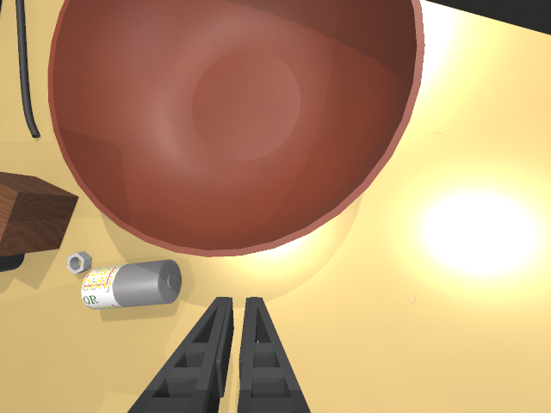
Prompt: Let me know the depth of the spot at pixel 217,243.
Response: About 12.6 centimetres.

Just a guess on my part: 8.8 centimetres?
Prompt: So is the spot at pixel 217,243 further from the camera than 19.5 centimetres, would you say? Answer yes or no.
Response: No.

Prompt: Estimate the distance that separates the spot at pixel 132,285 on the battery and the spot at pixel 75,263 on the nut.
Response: About 6.6 centimetres.

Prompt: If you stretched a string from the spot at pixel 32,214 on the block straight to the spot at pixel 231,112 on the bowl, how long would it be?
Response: About 13.6 centimetres.

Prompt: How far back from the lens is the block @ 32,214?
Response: About 16.3 centimetres.

